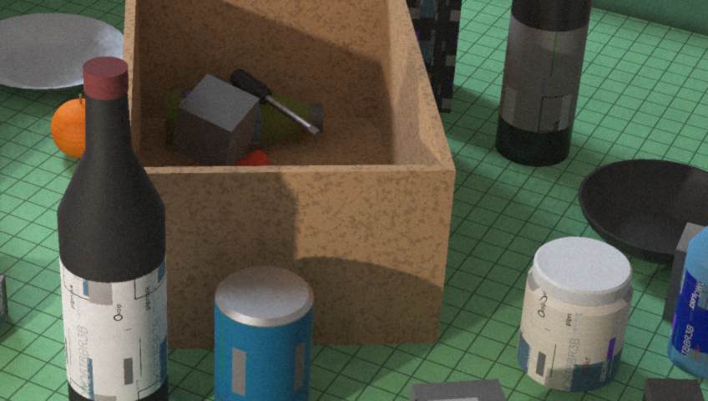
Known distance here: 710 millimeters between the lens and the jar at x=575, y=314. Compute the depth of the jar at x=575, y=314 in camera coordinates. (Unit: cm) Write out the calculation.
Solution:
Distance = 71.0 cm (your figure)
So the depth is 71.0 cm.
